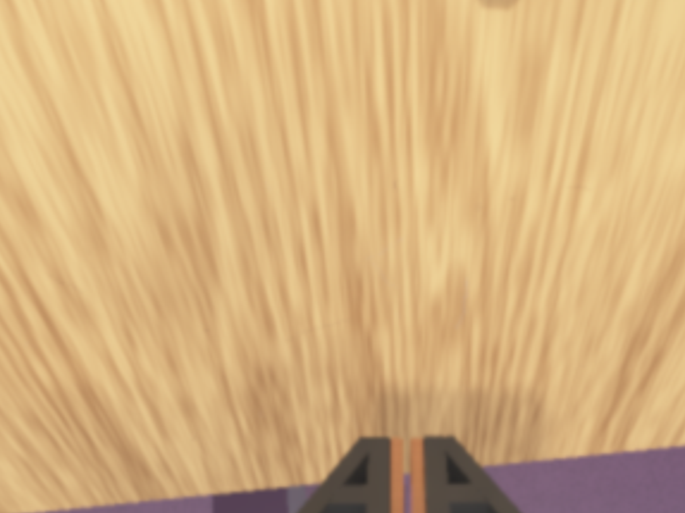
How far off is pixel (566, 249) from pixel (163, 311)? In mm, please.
144 millimetres
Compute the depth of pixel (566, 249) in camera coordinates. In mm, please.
283 millimetres
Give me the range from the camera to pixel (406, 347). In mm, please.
320 millimetres
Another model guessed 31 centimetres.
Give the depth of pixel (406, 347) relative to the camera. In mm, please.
320 millimetres
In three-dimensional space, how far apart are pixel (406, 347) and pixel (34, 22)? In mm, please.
177 millimetres
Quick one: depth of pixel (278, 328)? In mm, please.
305 millimetres
